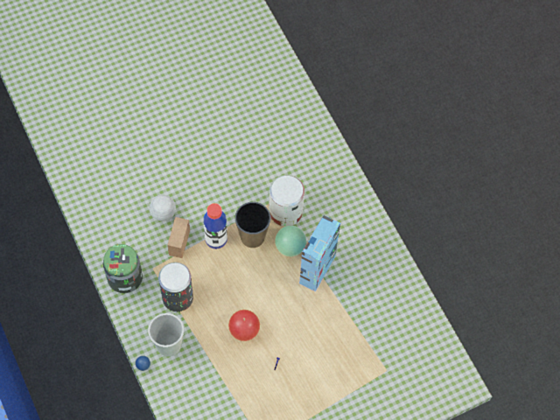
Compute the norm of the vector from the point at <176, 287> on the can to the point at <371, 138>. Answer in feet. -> 4.5 ft.
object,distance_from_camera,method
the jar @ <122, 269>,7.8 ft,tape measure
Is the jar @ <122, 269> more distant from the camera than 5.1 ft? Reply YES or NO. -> YES.
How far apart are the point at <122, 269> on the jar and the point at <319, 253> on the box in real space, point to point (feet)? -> 1.3 ft.
